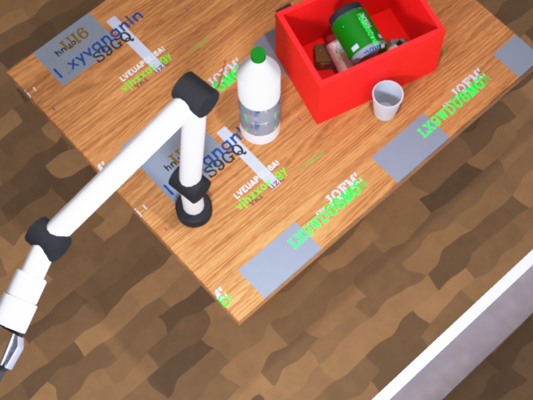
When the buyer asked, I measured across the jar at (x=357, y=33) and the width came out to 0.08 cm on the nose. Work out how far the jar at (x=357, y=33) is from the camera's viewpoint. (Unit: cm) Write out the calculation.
0.08 cm can't be right, so I'll go by the picture.
Real size: about 8.2 cm
Opposite edges: (340, 43), (373, 23)
Size in the image = sqrt((373 - 340)^2 + (43 - 23)^2) = 39 px
Focal length: about 1140 px
Depth = focal length * real size / size in the image = 1140 * 8.2 / 39 = 239.7 cm
